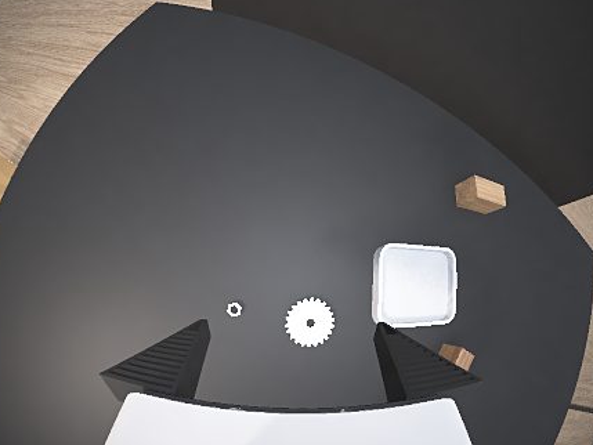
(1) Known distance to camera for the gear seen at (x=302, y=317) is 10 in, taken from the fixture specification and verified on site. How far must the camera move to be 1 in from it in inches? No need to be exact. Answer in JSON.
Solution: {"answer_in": 9}
